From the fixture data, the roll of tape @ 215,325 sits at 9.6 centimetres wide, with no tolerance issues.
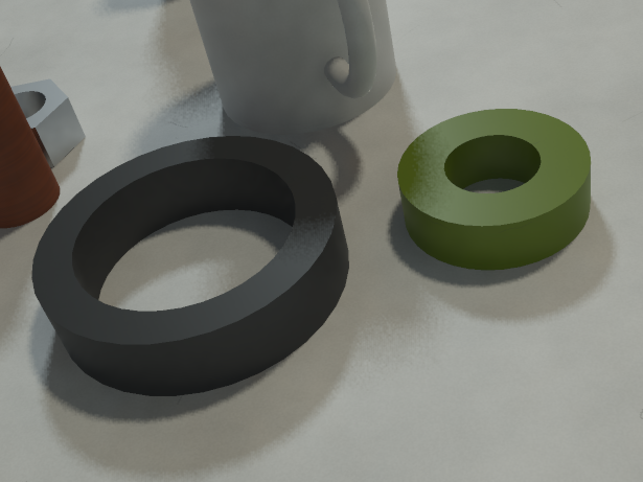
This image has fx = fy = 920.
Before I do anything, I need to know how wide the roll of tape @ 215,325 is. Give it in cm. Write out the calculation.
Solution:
True size = 9.6 cm (given)
Answer: 9.6 cm
